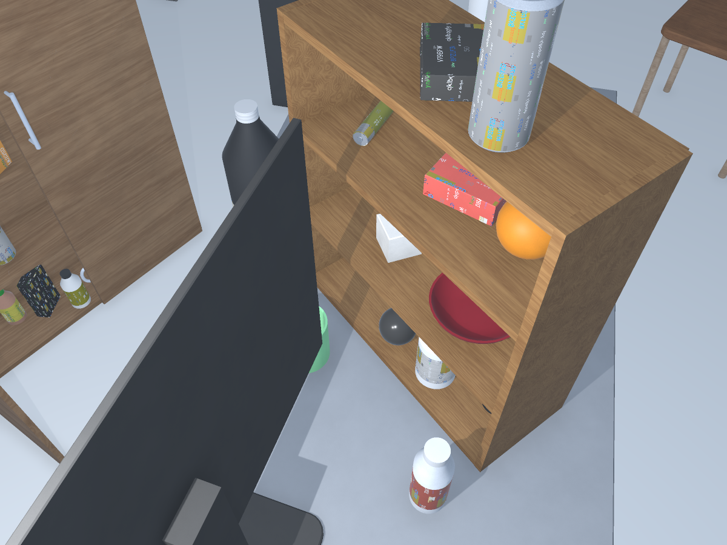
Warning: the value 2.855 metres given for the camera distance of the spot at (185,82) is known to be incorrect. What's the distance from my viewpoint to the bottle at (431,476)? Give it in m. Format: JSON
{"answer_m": 0.728}

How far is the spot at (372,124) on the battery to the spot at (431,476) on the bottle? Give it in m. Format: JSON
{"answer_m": 0.418}

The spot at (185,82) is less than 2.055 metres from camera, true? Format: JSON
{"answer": false}

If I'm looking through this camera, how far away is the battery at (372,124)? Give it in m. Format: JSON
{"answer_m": 0.773}

